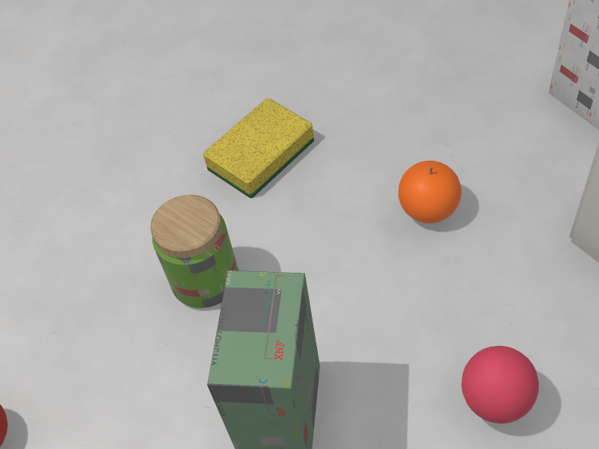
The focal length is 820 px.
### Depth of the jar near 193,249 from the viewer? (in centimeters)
Somewhere near 73 cm.

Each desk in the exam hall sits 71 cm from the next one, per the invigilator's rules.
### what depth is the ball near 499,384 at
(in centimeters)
The ball near 499,384 sits about 67 cm away.

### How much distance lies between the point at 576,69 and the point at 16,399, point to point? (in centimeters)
That's roughly 66 cm.

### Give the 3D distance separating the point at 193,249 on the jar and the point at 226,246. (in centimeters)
I get 4 cm.

